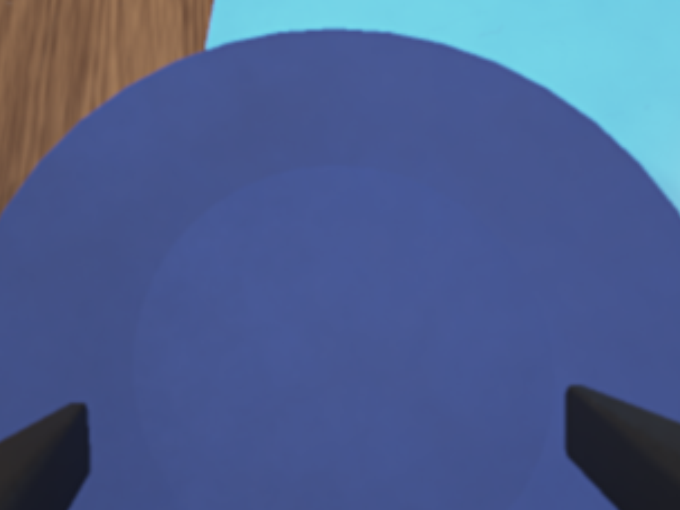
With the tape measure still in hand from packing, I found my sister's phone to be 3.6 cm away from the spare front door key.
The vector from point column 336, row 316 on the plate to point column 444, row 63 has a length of 10 cm.
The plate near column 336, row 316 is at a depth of 23 cm.
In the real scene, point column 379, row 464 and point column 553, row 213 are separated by 10 cm, point to point.
